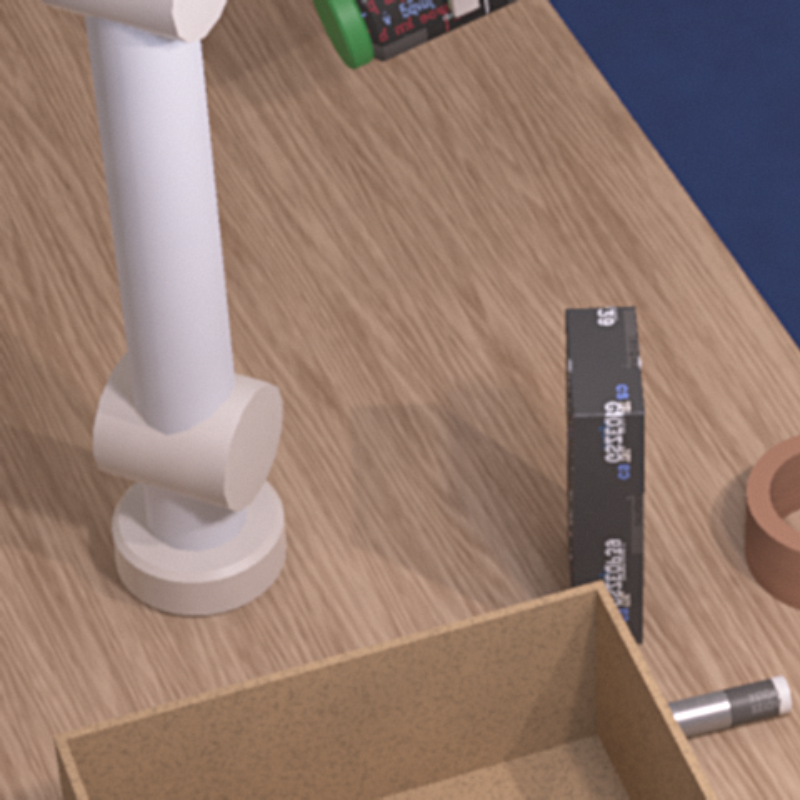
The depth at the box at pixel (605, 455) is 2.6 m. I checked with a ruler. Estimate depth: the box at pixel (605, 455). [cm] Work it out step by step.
Distance = 260.0 cm (given)
No estimate is needed, so the answer is 260.0 cm.
